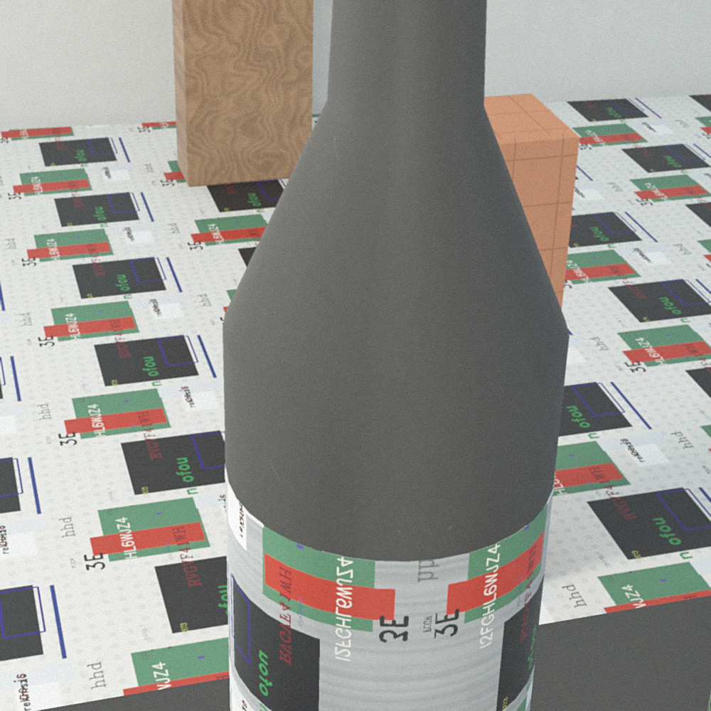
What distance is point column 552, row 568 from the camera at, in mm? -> 1892 millimetres.
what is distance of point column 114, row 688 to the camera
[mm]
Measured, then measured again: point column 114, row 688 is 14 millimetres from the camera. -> It looks closer to 1683 millimetres, so I'd double-check that 14 millimetres.
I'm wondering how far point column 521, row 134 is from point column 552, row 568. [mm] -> 600 millimetres.
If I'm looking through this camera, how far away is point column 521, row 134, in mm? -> 1560 millimetres.
